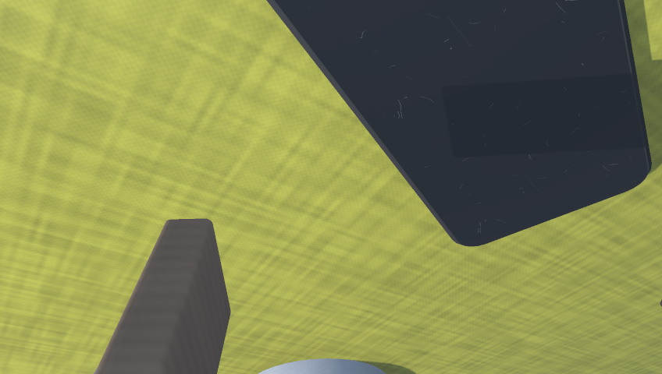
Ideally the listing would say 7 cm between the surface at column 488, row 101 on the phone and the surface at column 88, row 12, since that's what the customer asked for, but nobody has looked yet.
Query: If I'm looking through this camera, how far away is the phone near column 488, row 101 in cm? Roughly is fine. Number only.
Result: 13
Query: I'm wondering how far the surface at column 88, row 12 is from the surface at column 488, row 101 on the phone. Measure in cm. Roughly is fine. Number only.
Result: 10
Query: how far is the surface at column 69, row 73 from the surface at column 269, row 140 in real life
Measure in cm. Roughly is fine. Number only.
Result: 6
